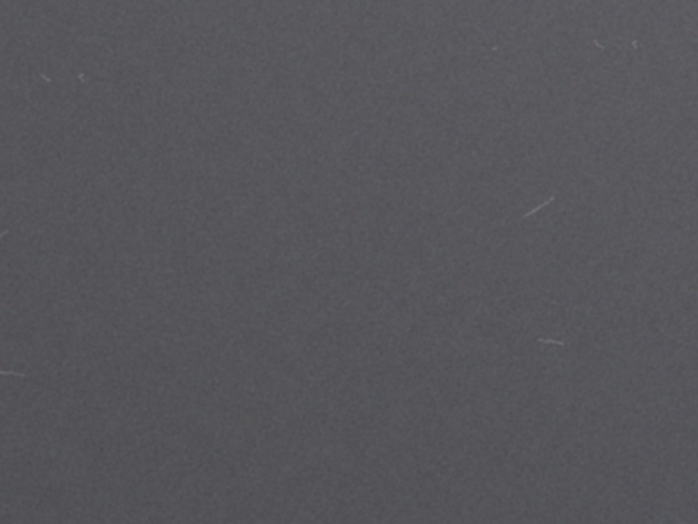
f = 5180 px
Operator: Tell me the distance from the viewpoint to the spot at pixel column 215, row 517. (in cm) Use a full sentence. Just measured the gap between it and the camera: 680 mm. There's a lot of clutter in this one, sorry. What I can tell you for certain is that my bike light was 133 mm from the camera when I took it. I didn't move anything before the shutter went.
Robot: Seen from the camera, the spot at pixel column 215, row 517 lies at a depth of 68 cm.
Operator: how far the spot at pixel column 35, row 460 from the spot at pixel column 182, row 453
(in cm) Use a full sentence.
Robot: The spot at pixel column 35, row 460 and the spot at pixel column 182, row 453 are 1.9 cm apart.
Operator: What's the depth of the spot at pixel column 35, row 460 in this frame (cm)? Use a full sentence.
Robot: The camera is separated from the spot at pixel column 35, row 460 by 67.6 cm.
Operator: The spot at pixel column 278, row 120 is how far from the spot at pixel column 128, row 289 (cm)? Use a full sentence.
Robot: A string stretched from the spot at pixel column 128, row 289 to the spot at pixel column 278, row 120 would measure 3.1 cm.
